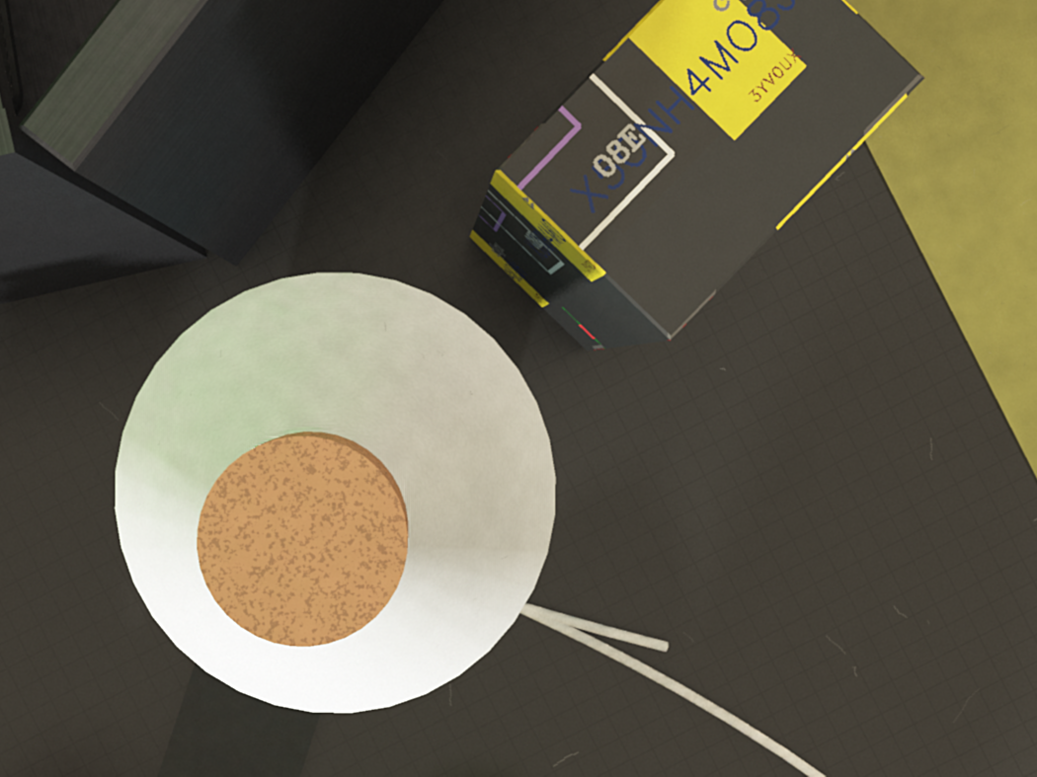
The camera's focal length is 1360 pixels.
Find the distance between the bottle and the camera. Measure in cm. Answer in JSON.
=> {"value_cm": 19.3}
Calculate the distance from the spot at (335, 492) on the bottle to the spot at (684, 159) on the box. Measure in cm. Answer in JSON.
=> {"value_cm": 17.8}
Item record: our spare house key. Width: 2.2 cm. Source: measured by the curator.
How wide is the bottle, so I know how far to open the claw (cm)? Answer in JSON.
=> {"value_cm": 8.6}
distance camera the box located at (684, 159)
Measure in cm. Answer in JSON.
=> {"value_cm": 33.6}
